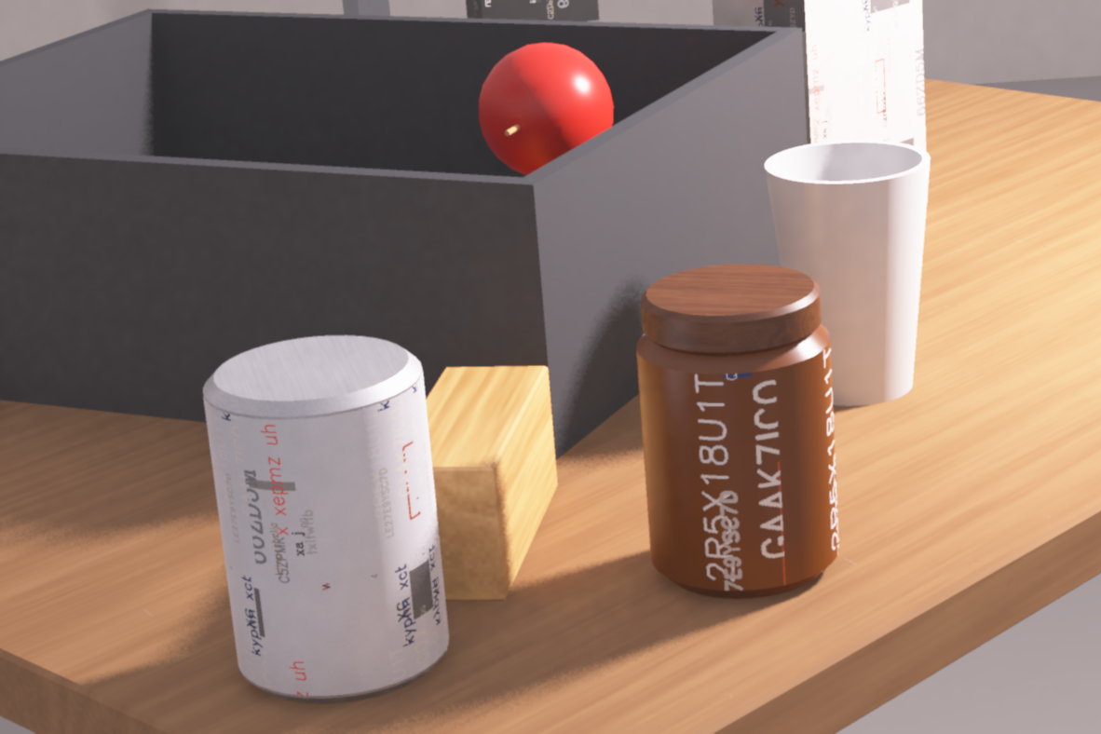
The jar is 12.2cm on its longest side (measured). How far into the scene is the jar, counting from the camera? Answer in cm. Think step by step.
True size = 12.2 cm (given)
Endpoints: (727, 265), (749, 597)
Size in pixels = sqrt((749 - 727)^2 + (597 - 265)^2) = 333 px
Focal length: about 2530 px
Distance = focal length * true size / size in pixels = 2530 * 12.2 / 333 = 92.7 cm
